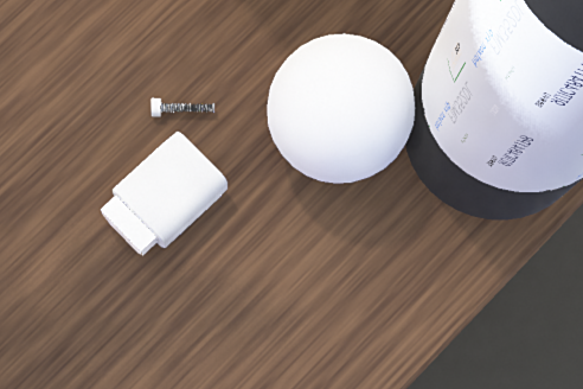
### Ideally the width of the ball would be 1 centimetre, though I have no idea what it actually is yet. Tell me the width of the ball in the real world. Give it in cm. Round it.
5

